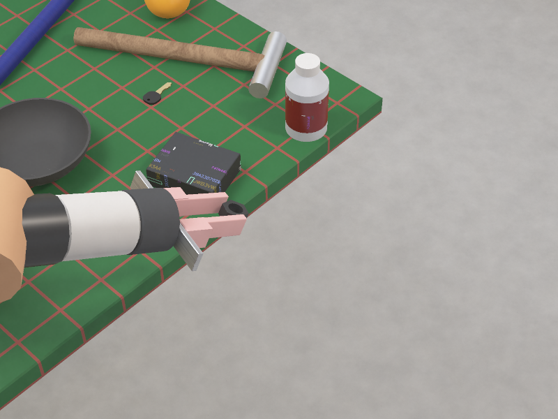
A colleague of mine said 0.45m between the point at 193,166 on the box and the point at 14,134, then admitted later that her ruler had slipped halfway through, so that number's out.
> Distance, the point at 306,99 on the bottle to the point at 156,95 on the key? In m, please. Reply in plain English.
Straight-line distance, the point at 306,99 on the bottle to the point at 156,95 on the key: 0.22m.
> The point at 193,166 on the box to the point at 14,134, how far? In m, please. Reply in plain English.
Measured in 3D, the distance from the point at 193,166 on the box to the point at 14,134 is 0.24m.
